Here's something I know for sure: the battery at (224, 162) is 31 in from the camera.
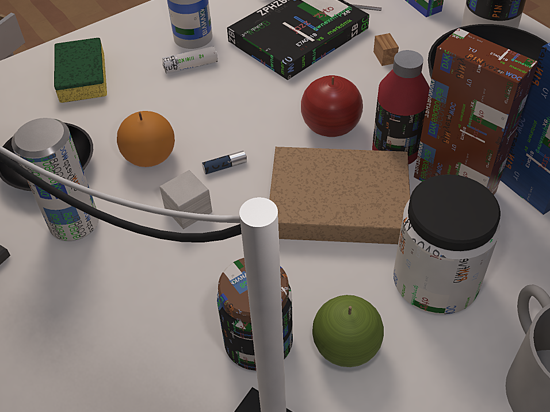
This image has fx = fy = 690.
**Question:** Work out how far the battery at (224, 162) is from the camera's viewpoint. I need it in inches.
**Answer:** 31 in, going by the figure you gave.

